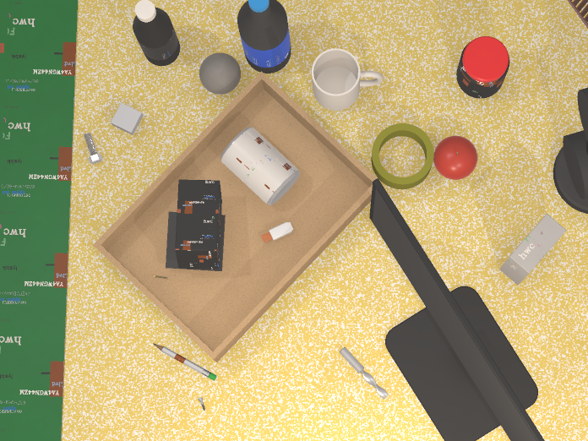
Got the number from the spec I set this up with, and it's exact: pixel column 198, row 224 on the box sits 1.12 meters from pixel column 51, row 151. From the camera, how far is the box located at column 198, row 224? 2.57 meters
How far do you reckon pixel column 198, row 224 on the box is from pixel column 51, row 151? 1.12 meters
